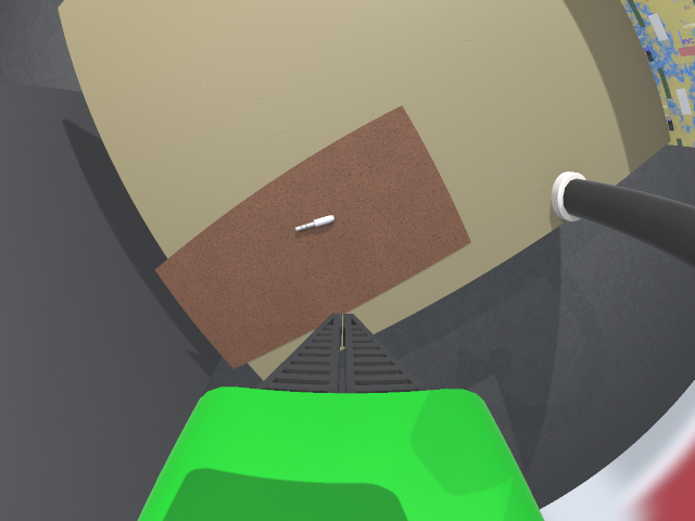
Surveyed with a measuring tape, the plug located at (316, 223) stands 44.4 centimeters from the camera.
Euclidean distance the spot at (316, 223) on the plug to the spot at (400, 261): 14.9 centimeters.
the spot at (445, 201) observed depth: 44.9 centimeters.
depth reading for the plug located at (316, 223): 44.4 centimeters.
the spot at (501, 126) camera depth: 41.1 centimeters.
